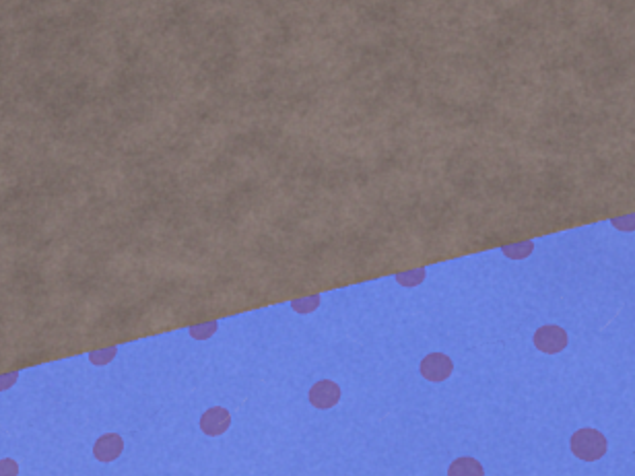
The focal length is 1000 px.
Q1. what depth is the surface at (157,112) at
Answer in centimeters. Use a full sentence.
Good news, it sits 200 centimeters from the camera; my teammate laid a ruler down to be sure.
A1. The range from the camera to the surface at (157,112) is 200 centimeters.

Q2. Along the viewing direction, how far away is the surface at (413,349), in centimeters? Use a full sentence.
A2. The camera is separated from the surface at (413,349) by 53 centimeters.

